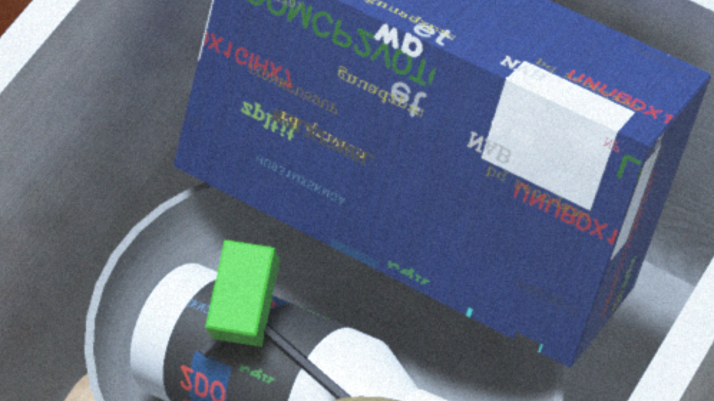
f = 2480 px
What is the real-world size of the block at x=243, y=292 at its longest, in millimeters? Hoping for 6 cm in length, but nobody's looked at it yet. 33
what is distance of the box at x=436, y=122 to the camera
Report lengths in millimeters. 861
